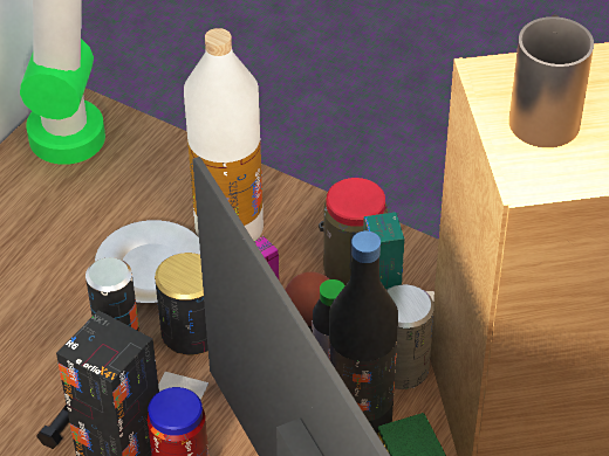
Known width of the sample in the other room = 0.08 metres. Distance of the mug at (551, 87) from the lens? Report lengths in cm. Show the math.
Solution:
Physical span ≈ 6.7 cm
Endpoints: (514, 75), (586, 87)
Span in pixels = √((586 - 514)² + (87 - 75)²) = 73 px
Focal length ≈ 1670 px
Depth = focal length × physical span / span in pixels = 1670 × 6.7 / 73 = 153.3 cm
